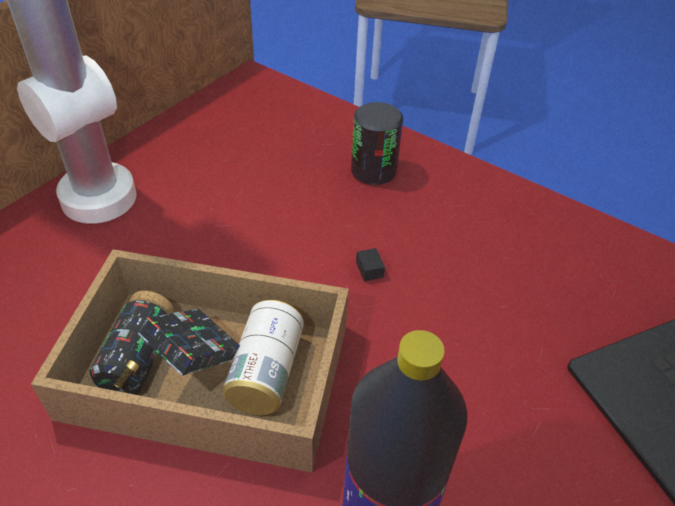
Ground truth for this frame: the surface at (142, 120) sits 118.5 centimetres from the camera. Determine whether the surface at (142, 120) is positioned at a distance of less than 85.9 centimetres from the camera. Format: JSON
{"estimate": false}

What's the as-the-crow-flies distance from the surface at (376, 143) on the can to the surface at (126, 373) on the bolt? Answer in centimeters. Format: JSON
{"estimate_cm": 51.3}

